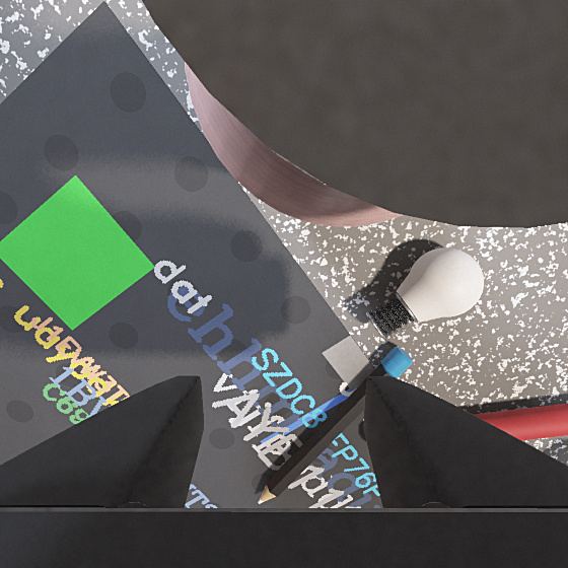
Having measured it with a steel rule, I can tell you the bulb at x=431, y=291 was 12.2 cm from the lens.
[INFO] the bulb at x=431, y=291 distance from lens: 12.2 cm
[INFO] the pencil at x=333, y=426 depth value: 15.5 cm
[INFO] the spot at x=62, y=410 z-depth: 16.4 cm
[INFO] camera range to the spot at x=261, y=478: 17.6 cm
